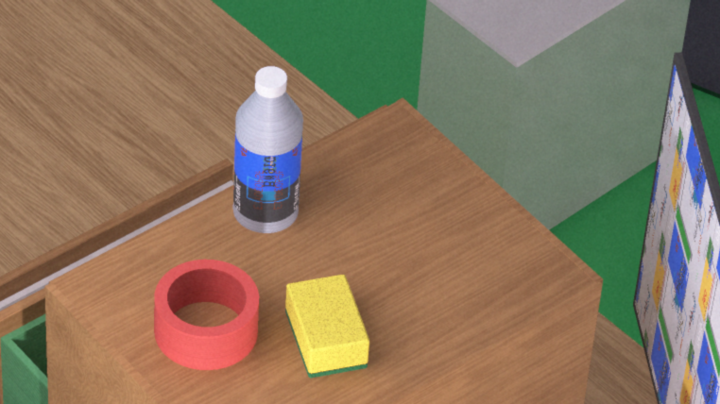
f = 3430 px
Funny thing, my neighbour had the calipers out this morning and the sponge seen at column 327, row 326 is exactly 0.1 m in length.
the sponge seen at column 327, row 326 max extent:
0.1 m.
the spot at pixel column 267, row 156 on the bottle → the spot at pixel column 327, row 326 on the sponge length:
0.19 m.
